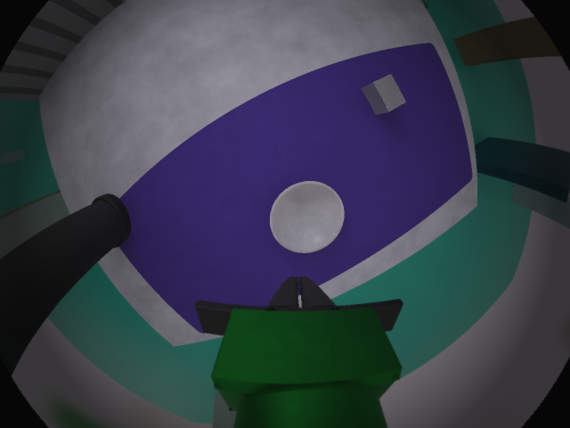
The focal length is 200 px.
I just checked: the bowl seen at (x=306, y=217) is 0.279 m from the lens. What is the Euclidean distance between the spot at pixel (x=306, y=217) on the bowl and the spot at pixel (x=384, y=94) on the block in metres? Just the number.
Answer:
0.202
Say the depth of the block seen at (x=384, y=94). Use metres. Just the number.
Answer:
0.202
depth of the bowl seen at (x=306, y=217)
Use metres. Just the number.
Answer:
0.279
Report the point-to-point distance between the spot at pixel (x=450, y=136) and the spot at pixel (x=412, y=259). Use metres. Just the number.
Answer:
1.403
